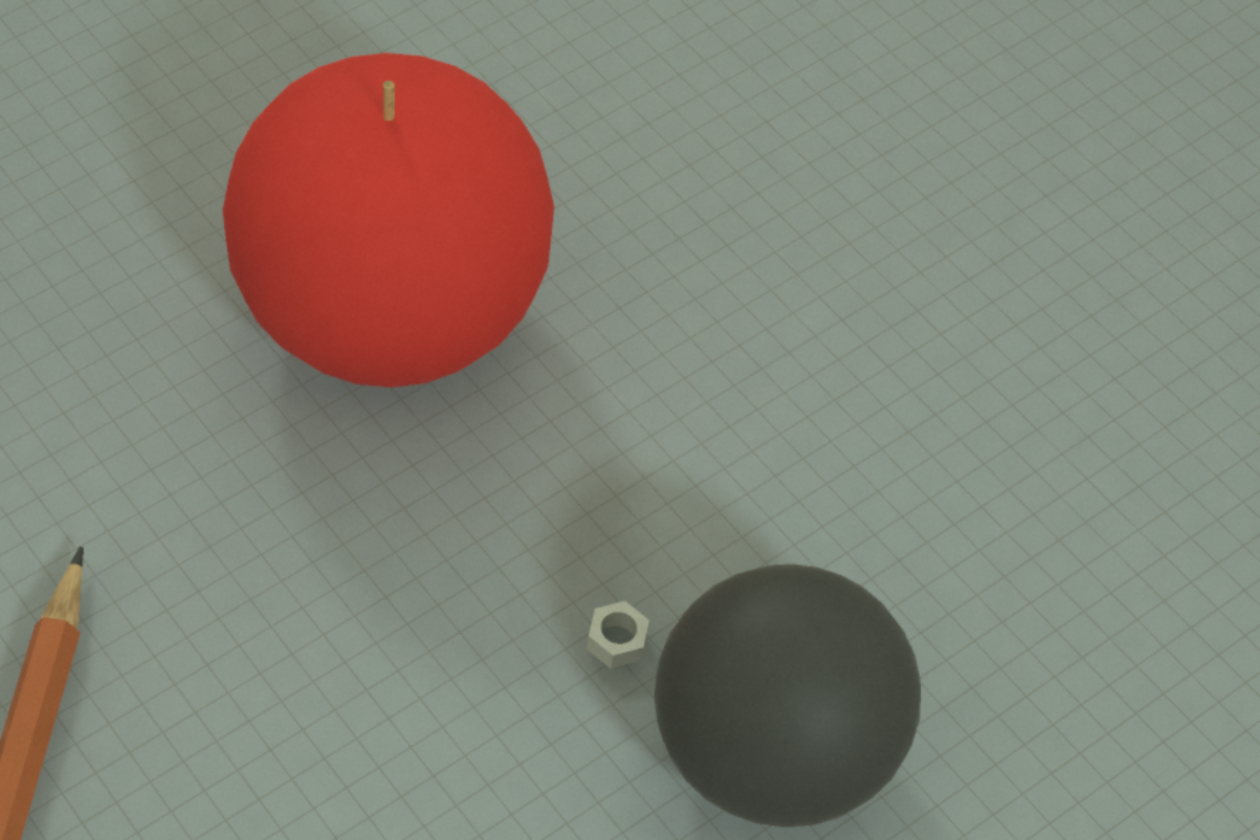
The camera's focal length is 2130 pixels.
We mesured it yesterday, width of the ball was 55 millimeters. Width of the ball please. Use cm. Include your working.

Actual size ≈ 5.5 cm (your figure)
No estimate is needed, so the answer is 5.5 cm.
